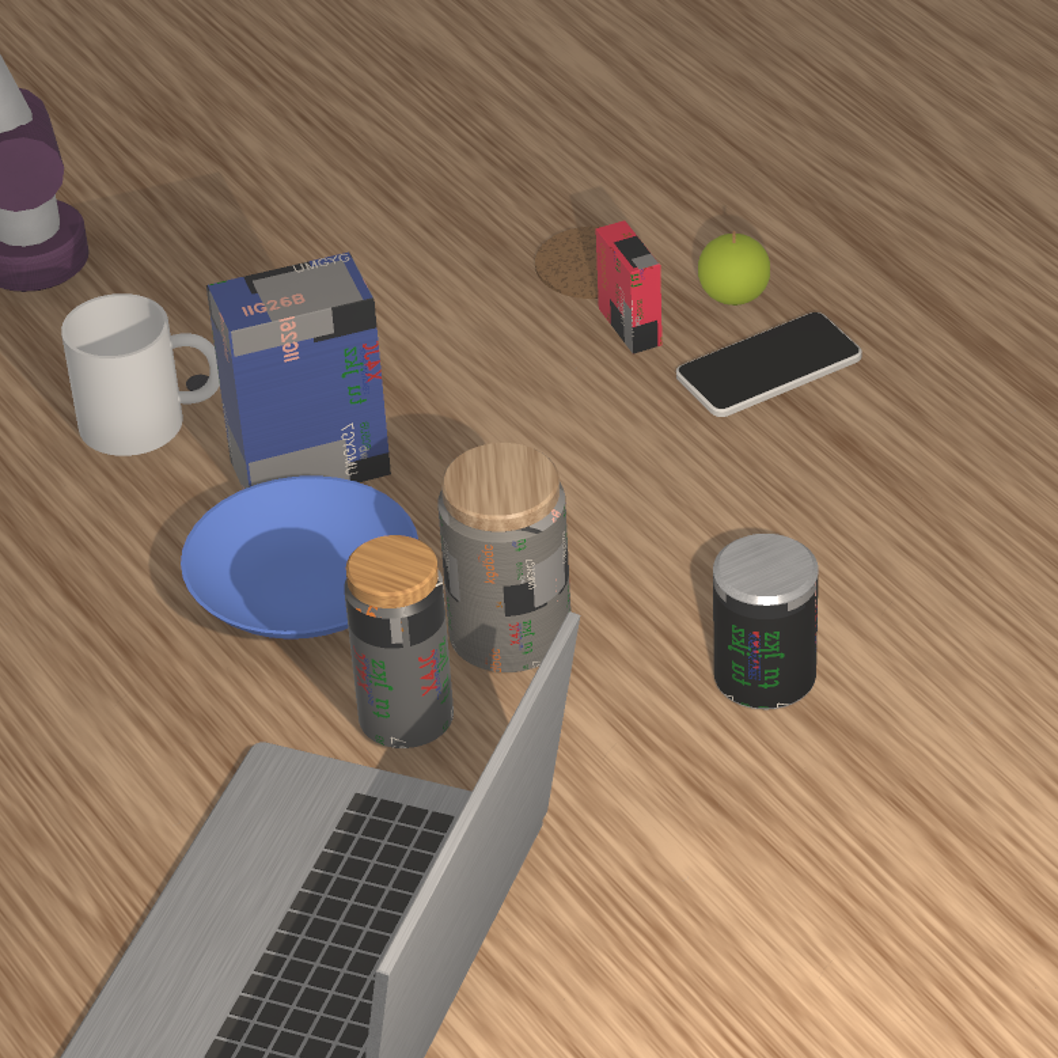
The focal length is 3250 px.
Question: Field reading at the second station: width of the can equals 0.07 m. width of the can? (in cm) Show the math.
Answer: True size ≈ 7.0 cm (as stated)
So the width is 7.0 cm.
